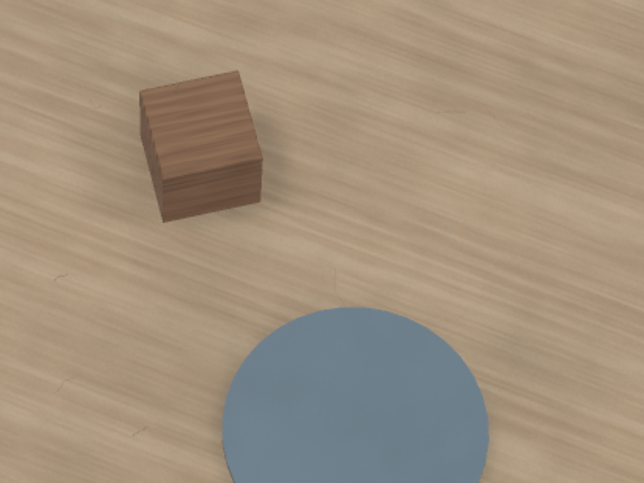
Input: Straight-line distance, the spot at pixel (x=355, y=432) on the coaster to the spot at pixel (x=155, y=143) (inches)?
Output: 4.6 inches
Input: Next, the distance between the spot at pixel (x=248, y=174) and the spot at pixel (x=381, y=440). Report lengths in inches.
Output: 3.9 inches
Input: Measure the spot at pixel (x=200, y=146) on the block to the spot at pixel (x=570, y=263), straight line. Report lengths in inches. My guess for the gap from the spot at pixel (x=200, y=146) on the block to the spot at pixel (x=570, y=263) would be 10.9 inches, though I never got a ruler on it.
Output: 5.2 inches
